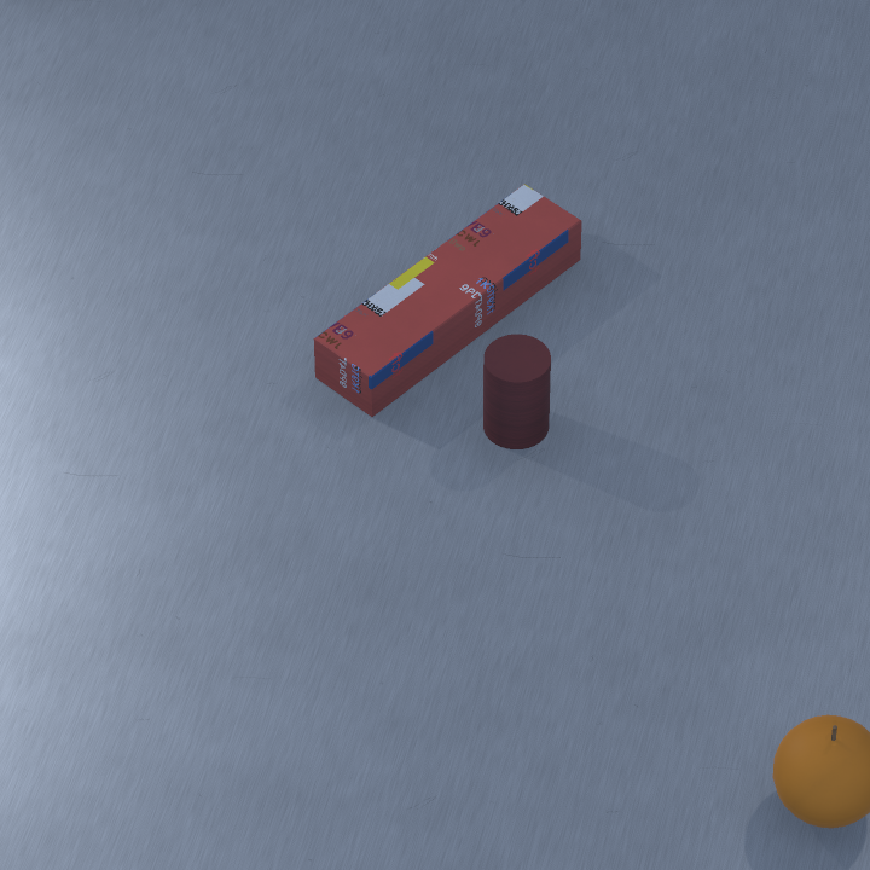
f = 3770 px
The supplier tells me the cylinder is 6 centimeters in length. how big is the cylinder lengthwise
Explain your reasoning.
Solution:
Physical size ≈ 6.0 cm (as stated)
No estimate is needed, so the answer is 6.0 cm.
